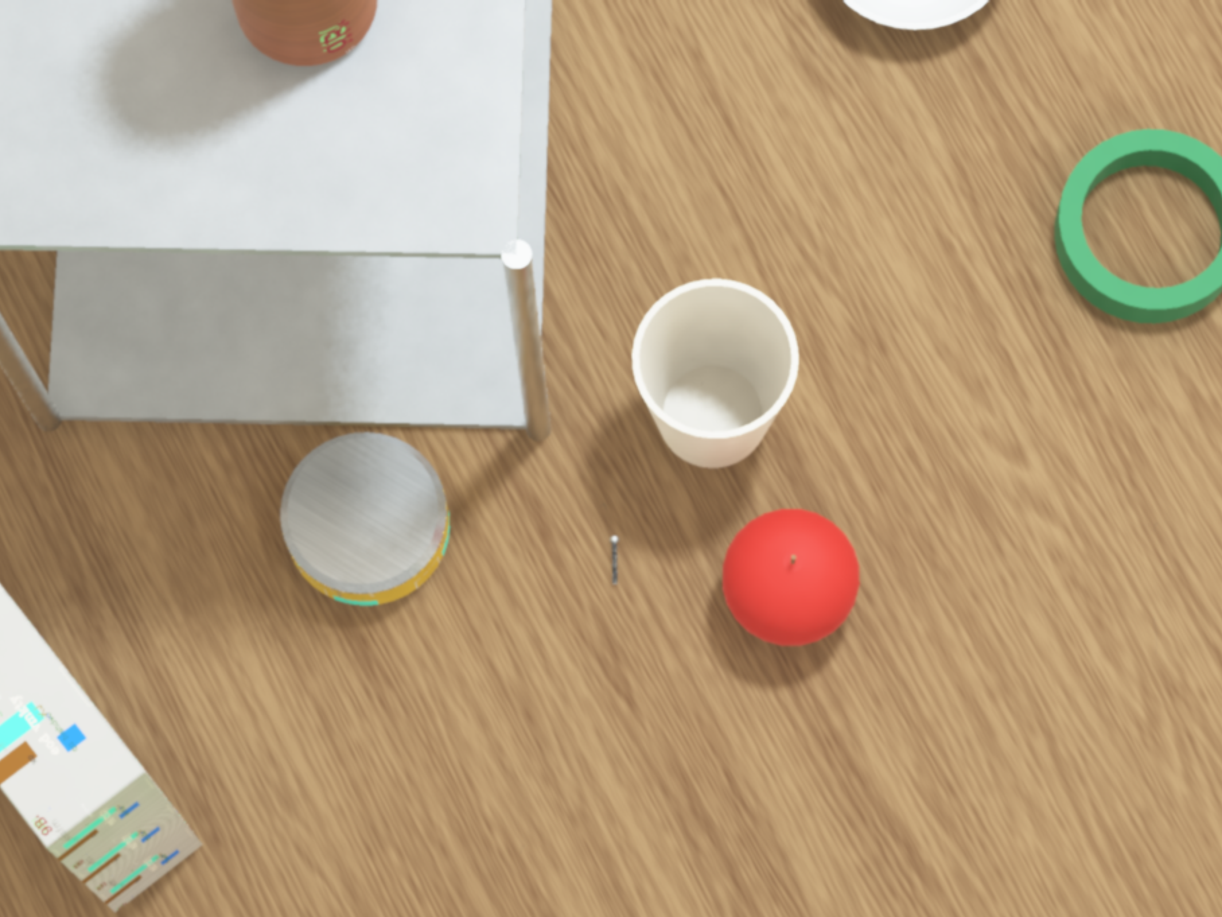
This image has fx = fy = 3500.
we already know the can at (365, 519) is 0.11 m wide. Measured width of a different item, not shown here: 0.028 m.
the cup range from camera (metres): 2.39
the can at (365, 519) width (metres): 0.11
